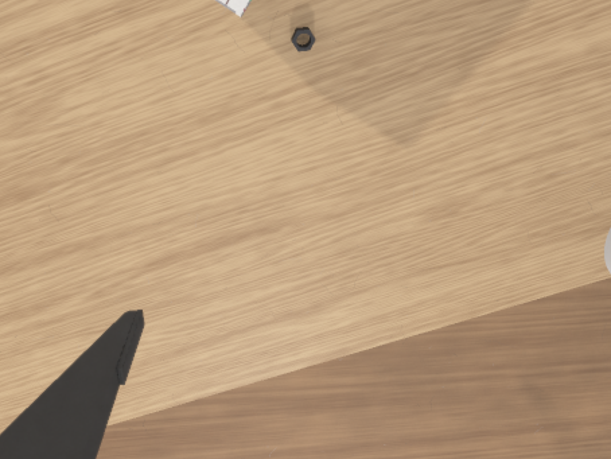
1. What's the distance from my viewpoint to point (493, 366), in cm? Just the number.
40.6
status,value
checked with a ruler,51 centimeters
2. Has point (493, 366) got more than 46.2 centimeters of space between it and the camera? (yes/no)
Yes
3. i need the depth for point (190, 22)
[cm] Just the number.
31.7
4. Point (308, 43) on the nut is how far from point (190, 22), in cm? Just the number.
6.9
